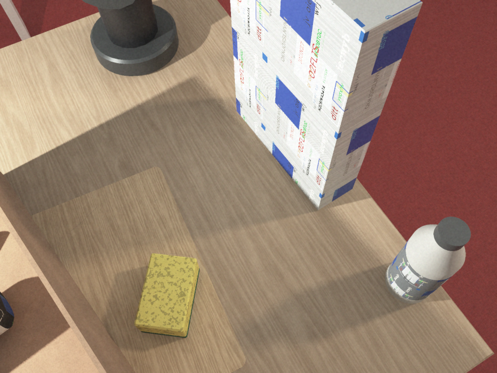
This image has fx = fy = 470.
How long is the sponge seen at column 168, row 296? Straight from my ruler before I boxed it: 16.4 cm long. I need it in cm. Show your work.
Real span = 16.4 cm, as given
So the length is 16.4 cm.
